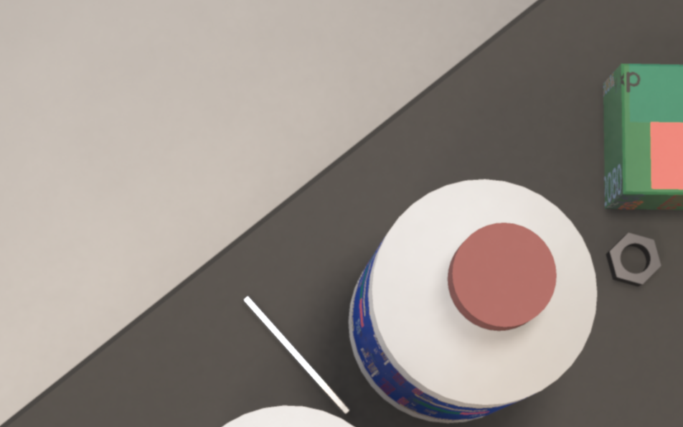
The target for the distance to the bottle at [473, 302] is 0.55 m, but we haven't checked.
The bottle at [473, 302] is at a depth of 0.664 m.
